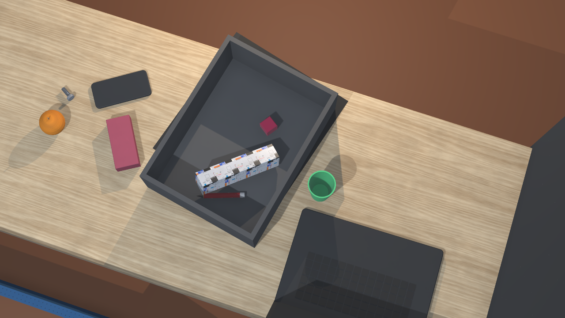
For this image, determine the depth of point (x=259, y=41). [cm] 273 cm.
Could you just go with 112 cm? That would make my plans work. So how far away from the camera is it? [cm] 273 cm.
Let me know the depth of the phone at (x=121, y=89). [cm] 204 cm.
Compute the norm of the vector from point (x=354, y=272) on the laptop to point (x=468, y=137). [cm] 44 cm.
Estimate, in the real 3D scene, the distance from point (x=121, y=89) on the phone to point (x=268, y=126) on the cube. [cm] 38 cm.
